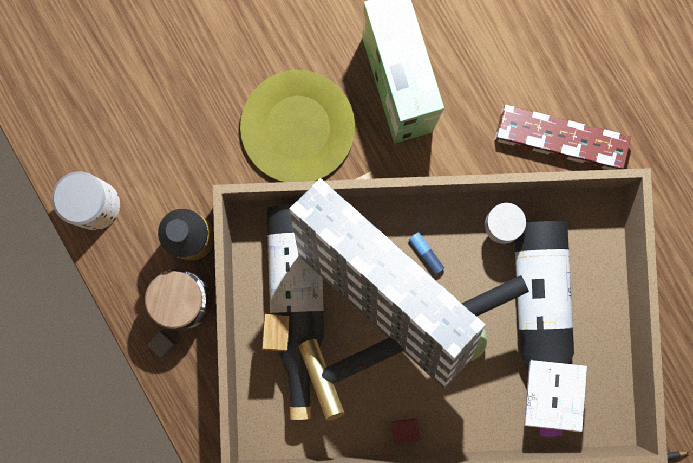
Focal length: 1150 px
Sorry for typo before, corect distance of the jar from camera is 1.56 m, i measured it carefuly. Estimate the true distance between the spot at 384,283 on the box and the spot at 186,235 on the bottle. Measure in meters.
0.29
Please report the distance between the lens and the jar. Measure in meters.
1.56
